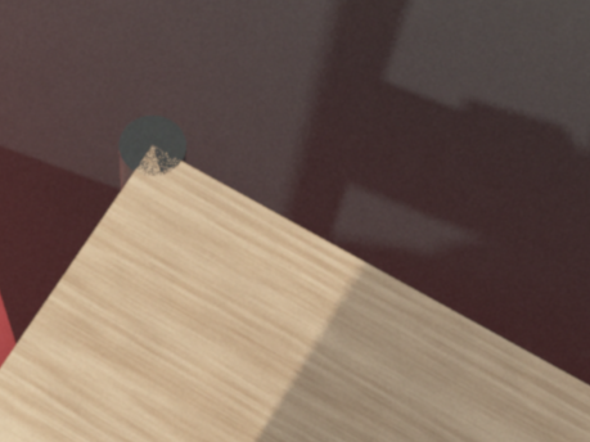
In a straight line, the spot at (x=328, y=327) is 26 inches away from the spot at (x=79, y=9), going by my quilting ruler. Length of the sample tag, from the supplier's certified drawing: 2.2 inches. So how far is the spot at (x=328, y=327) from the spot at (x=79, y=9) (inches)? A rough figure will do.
26 inches
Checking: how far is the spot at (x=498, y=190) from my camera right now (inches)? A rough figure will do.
40 inches
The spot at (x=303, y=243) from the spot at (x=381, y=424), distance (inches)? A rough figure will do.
2 inches
